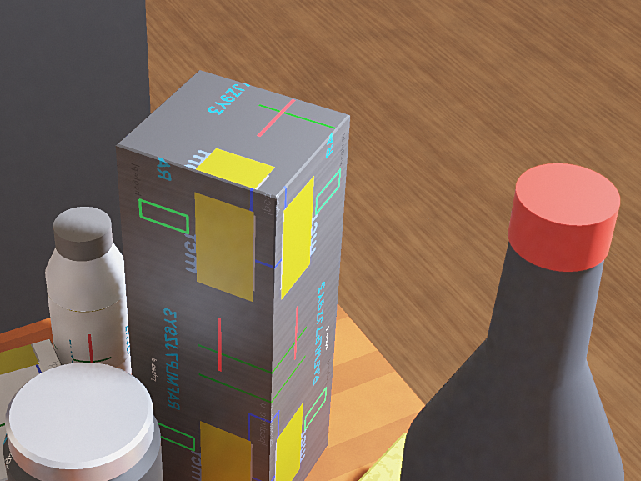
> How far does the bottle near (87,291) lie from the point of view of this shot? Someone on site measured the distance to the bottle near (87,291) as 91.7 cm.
You said it's 91.7 cm.
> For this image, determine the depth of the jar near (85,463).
Depth: 73.6 cm.
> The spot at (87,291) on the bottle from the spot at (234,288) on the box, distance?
It comes to 20.1 cm.
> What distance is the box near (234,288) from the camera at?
It's 75.3 cm away.
